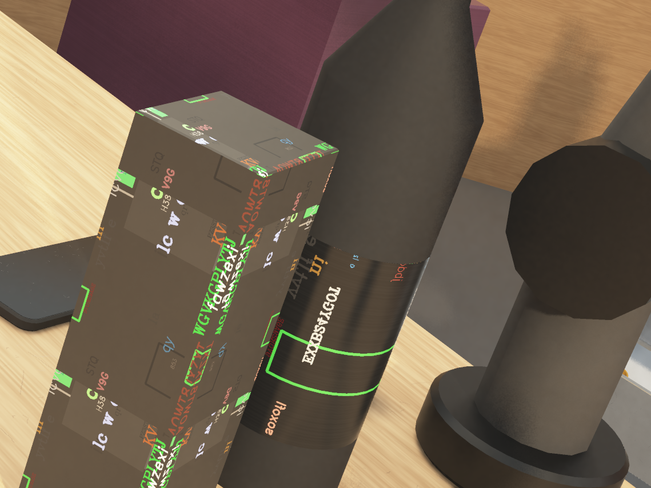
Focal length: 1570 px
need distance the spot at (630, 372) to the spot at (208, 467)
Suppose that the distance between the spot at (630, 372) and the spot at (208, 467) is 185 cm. 185 cm
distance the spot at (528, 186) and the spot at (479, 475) 15 cm
